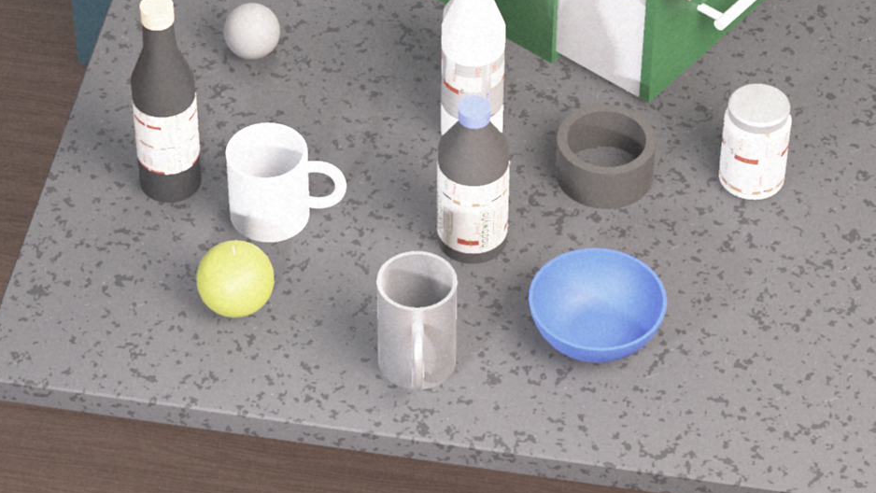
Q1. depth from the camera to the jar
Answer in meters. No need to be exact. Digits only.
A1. 2.8

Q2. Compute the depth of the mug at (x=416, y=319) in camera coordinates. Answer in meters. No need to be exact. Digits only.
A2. 2.7

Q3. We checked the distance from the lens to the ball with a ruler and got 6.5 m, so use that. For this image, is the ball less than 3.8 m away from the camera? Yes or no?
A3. No

